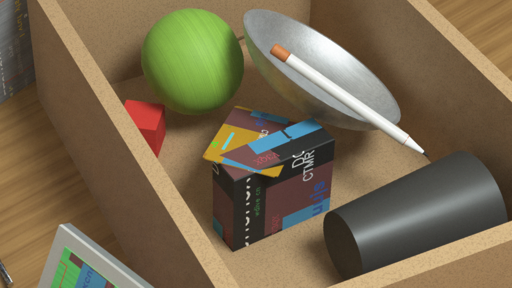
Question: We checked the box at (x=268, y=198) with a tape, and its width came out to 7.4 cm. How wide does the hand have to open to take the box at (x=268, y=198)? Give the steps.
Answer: Actual size ~ 7.4 cm, as given
There's nothing to calculate: the width is 7.4 cm.
